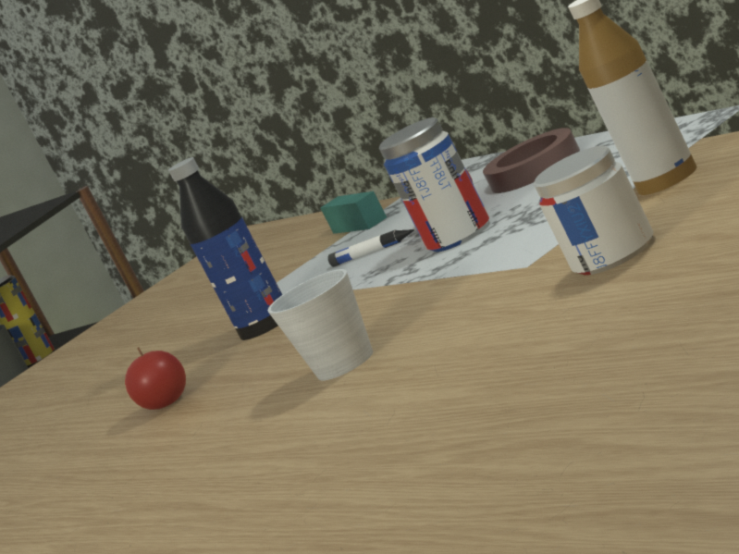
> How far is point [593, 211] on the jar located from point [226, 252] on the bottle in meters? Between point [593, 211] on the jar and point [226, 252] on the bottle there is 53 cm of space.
0.53 m
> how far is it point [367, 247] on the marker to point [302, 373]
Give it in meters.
0.35 m
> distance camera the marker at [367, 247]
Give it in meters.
2.63 m
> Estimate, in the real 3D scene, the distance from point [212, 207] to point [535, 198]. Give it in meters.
0.34 m
